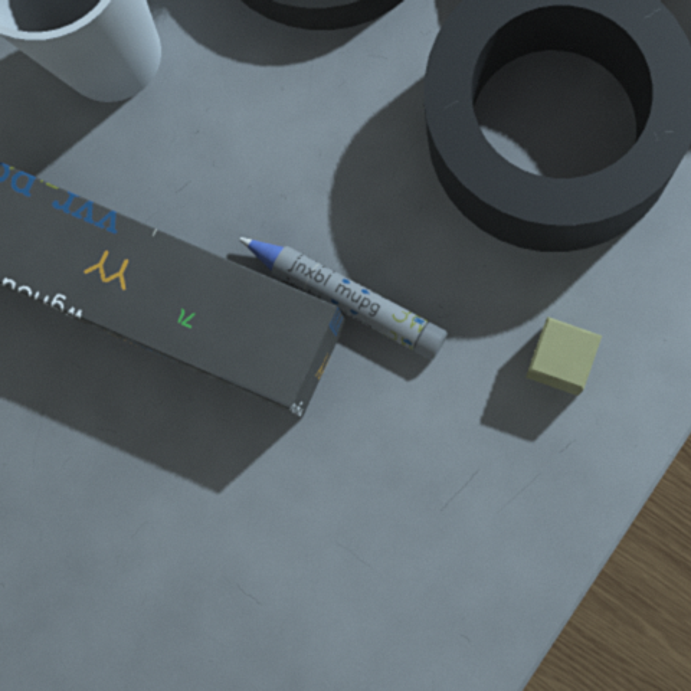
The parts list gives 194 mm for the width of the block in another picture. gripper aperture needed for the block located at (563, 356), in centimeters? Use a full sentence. The width across the block located at (563, 356) works out to 2.4 cm.
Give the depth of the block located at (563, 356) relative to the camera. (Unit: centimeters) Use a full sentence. Along the camera's viewing axis, the block located at (563, 356) is 49.8 cm out.
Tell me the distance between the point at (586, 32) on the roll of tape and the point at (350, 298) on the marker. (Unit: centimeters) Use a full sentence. In the real scene, the point at (586, 32) on the roll of tape and the point at (350, 298) on the marker are separated by 15.7 cm, point to point.
